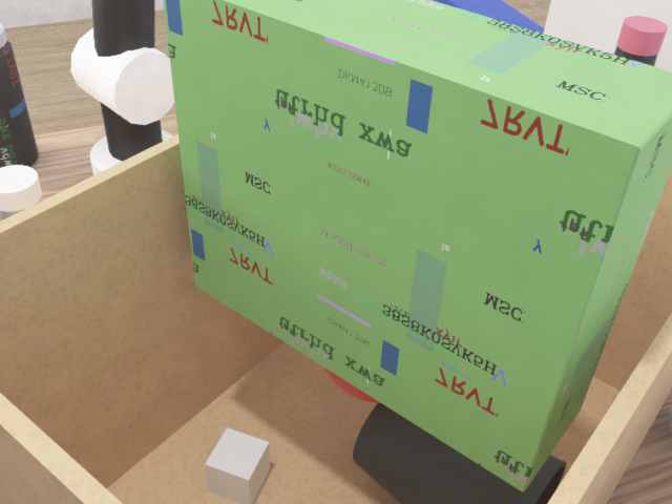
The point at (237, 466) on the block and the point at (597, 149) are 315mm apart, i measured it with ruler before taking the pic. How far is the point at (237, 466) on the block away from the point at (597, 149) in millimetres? 315
